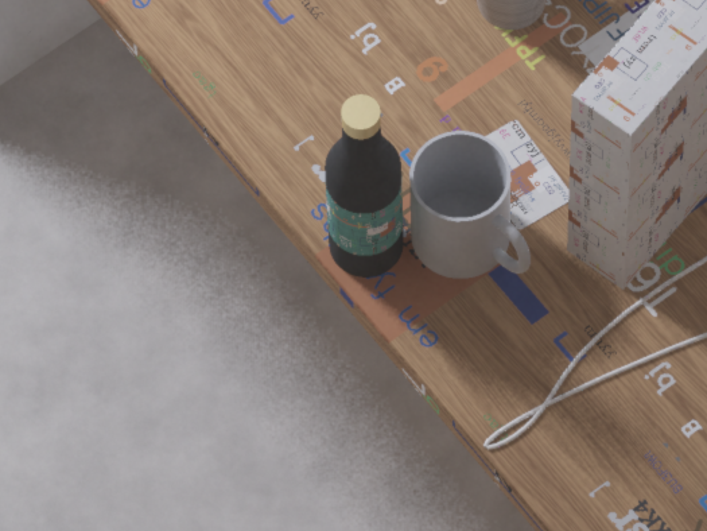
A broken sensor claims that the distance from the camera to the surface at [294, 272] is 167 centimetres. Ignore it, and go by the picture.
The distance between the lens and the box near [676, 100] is 438 centimetres.
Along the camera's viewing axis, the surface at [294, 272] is 532 centimetres out.
